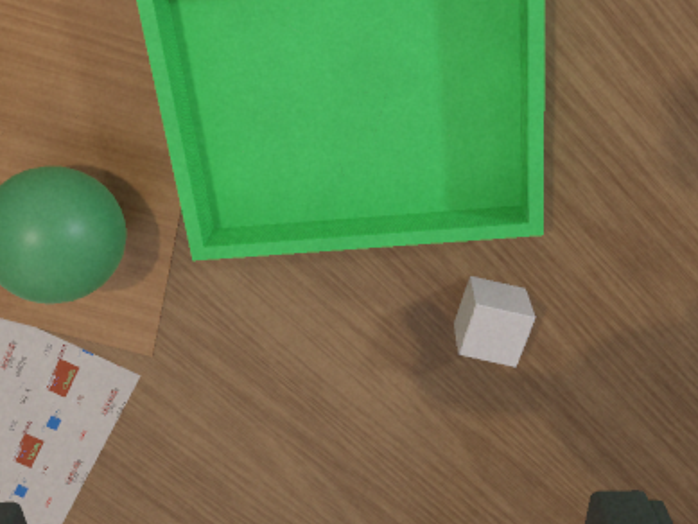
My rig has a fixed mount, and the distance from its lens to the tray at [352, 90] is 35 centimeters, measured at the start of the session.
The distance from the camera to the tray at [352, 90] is 35 centimeters.
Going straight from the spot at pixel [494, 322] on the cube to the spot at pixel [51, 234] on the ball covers 21.6 centimeters.
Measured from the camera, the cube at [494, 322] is 37.1 centimeters away.
